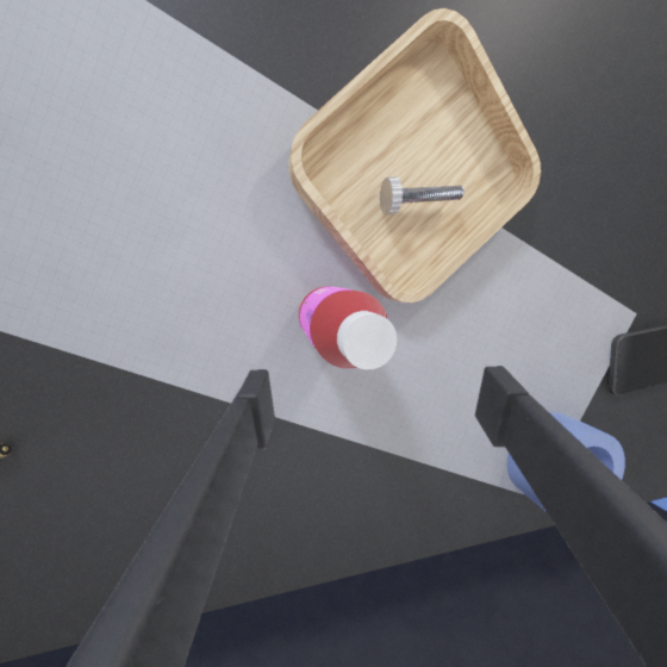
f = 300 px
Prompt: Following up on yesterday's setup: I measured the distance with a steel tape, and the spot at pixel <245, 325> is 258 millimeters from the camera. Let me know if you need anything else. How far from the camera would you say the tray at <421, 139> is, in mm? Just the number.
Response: 259

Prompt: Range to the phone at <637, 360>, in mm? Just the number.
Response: 358

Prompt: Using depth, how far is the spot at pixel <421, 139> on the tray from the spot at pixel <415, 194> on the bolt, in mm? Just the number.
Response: 55

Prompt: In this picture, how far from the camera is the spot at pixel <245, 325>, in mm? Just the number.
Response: 258

